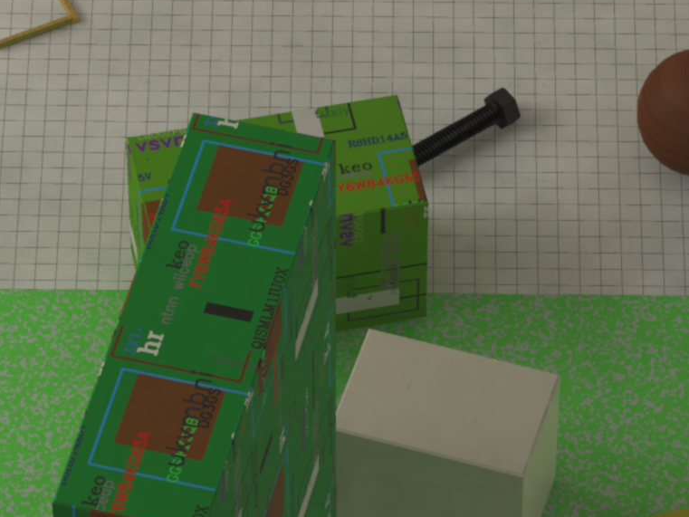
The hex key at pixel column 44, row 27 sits 233 centimeters from the camera.
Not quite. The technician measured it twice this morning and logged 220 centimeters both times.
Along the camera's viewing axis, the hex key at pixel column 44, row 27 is 220 centimeters out.
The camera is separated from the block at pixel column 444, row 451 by 198 centimeters.
